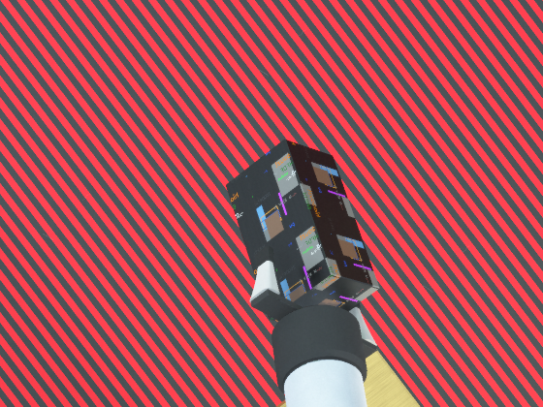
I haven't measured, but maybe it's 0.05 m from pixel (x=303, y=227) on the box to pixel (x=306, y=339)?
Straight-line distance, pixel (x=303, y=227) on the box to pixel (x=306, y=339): 0.11 m.
